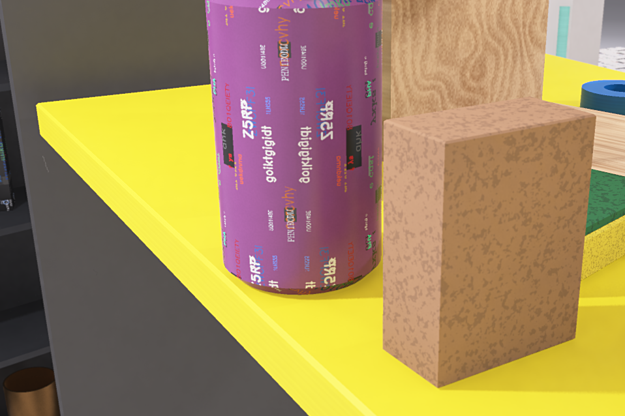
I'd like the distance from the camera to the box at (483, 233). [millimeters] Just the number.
335
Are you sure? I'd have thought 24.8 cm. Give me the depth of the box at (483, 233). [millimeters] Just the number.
335
